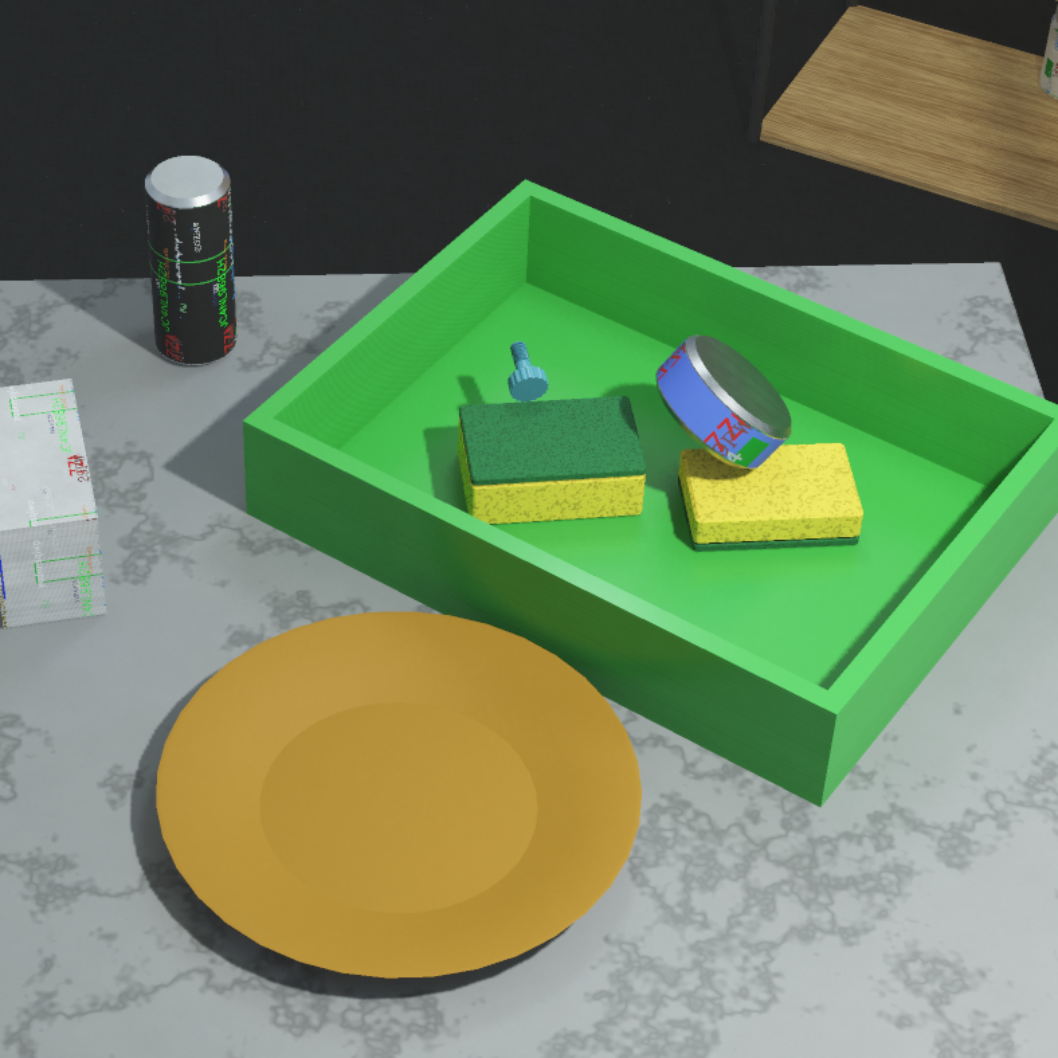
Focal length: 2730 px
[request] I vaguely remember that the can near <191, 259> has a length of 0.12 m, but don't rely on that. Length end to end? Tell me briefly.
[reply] It measures roughly 0.14 m.
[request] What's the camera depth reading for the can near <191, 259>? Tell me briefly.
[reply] It's roughly 1.7 m from the lens.
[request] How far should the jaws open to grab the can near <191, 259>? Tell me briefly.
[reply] My estimate is 0.05 m.
